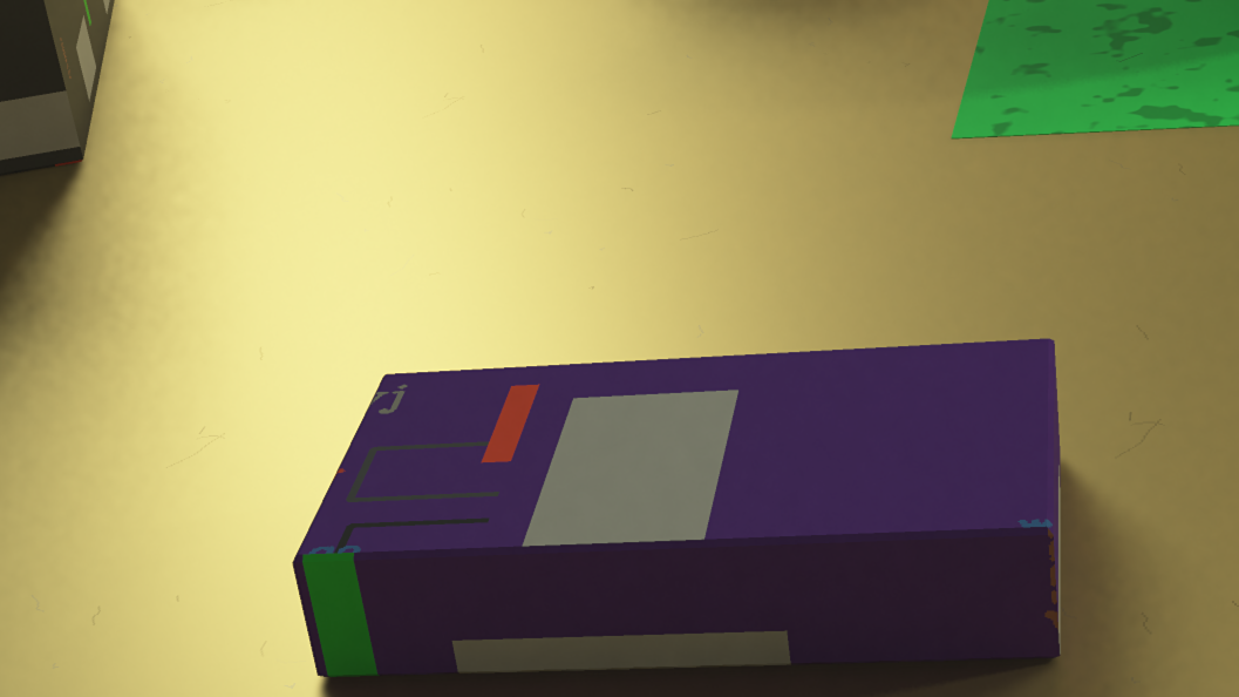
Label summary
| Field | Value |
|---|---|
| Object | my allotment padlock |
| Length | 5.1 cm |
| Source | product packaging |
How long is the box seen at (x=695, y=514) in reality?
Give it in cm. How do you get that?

Distance from the camera ≈ 35.0 cm
Endpoints: (314, 517), (1058, 498)
Size in the image = √((1058 - 314)² + (517 - 498)²) = 744 px
Focal length ≈ 2550 px
Actual size = distance from the camera × size in the image / focal length = 35.0 × 744 / 2550 = 10.2 cm
